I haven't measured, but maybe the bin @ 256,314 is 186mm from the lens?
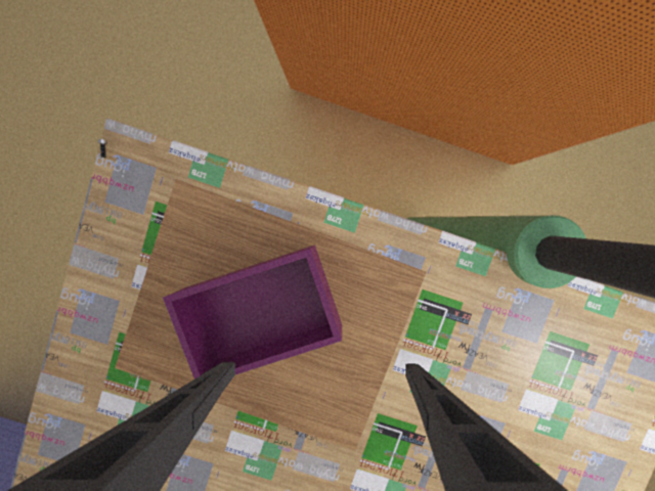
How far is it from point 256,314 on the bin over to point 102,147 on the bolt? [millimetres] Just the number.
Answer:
273
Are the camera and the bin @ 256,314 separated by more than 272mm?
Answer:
Yep
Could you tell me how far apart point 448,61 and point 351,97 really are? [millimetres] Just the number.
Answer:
423
